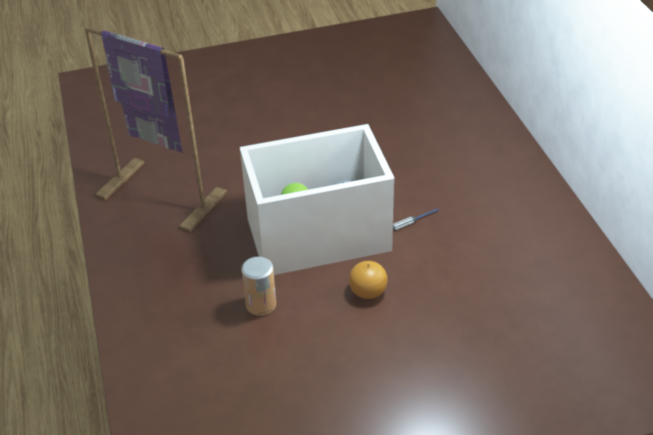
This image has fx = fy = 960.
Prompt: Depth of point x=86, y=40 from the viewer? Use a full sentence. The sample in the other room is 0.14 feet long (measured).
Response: In camera coordinates, point x=86, y=40 has a depth of 14.7 feet.

